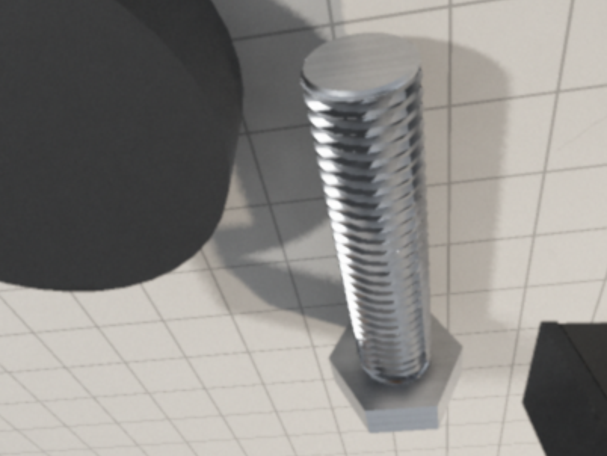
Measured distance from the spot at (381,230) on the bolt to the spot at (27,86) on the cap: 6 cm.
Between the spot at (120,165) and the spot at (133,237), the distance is 1.7 cm.
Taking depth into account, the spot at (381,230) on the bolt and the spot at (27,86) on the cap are 6 cm apart.
